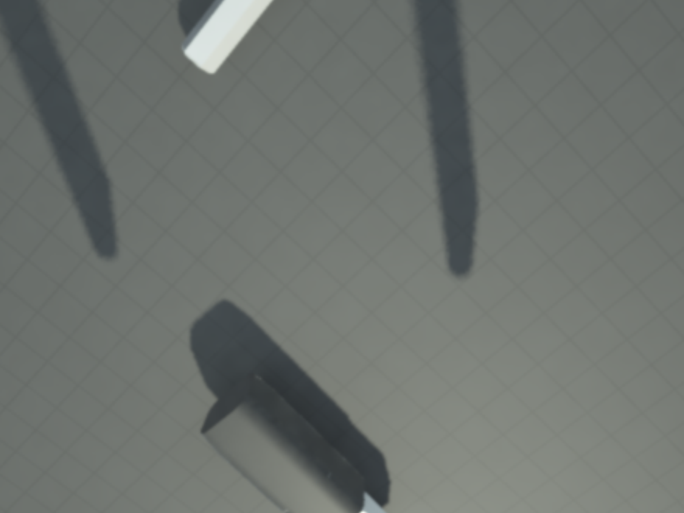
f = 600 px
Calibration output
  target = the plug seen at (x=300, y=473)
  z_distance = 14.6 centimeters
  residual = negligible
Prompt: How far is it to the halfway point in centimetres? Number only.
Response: 7.3

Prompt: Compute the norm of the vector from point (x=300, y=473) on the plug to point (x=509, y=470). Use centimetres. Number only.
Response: 6

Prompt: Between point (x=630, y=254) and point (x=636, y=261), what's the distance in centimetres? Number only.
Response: 0.3

